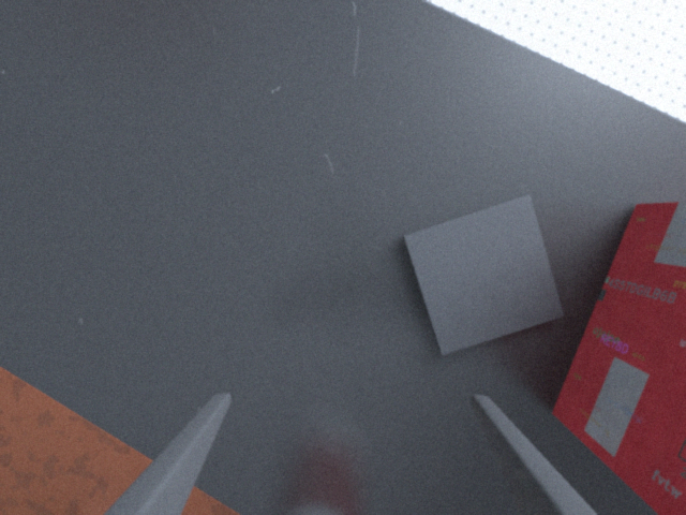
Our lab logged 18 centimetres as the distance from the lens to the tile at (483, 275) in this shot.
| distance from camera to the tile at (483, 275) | 18 centimetres |
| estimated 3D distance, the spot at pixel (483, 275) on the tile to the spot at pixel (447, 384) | 6 centimetres |
